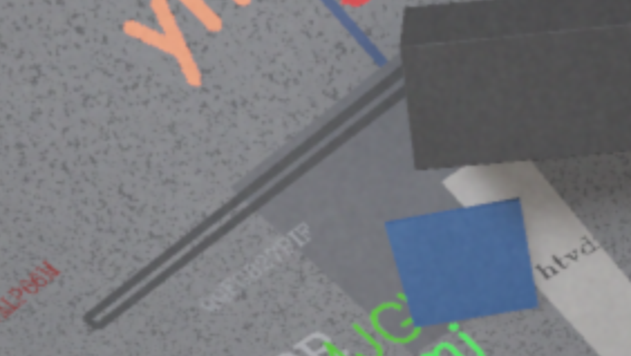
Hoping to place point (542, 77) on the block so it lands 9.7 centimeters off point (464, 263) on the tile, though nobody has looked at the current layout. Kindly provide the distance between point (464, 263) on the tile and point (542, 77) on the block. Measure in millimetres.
About 95 millimetres.
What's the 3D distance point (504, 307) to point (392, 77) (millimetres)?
~101 millimetres
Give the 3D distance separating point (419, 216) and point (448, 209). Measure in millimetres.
My estimate is 11 millimetres.
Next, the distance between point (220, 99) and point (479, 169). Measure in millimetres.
~89 millimetres
